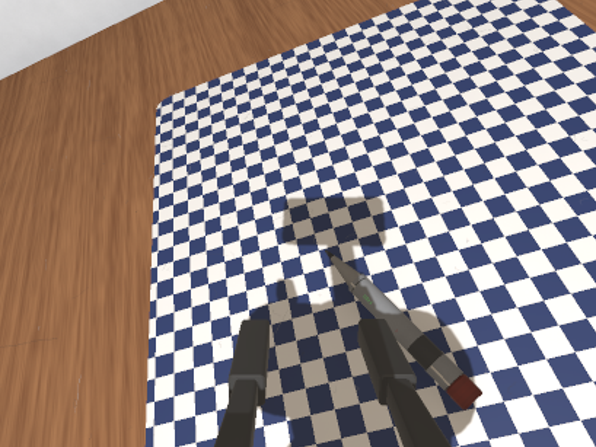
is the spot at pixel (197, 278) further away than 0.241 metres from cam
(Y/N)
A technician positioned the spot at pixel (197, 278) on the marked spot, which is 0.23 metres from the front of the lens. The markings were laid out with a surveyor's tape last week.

N

